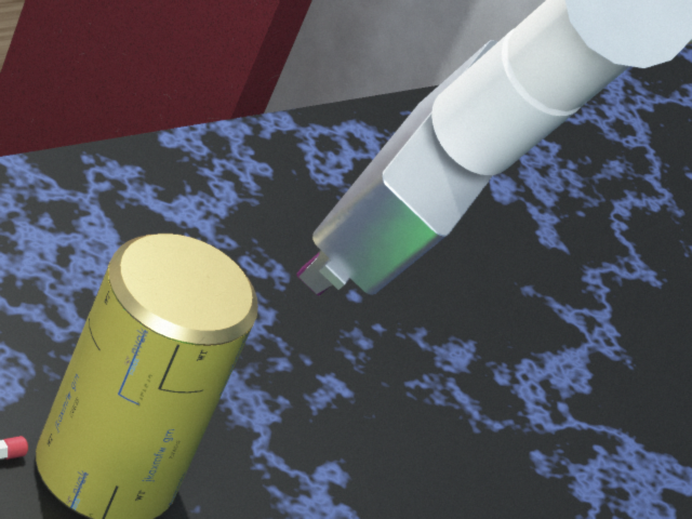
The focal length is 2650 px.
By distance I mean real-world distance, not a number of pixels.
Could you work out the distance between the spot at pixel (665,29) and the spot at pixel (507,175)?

49.6 centimetres

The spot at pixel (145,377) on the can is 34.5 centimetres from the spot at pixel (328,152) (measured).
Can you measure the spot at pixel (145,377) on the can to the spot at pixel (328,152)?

34.5 centimetres

